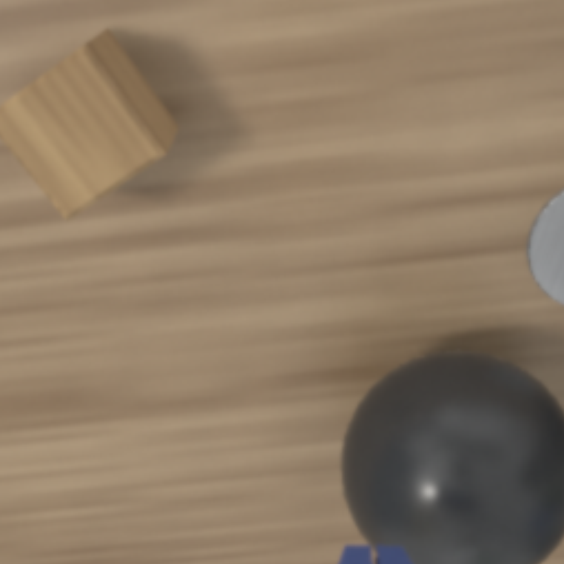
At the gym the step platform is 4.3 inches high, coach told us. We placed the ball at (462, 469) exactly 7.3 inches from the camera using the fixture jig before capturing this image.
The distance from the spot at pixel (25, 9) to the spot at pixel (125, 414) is 4.1 inches.
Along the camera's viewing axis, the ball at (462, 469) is 7.3 inches out.
